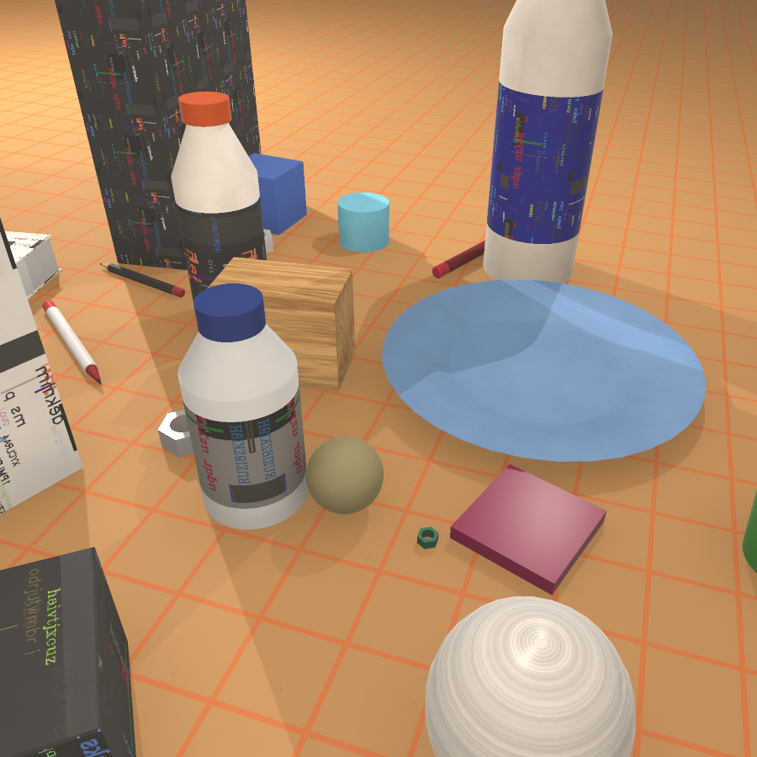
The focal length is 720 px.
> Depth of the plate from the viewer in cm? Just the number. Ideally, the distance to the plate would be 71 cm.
48.3
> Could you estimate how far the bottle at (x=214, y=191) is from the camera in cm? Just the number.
44.7
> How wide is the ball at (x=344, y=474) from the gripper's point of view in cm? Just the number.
3.8
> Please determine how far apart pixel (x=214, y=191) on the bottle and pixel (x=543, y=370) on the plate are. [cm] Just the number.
24
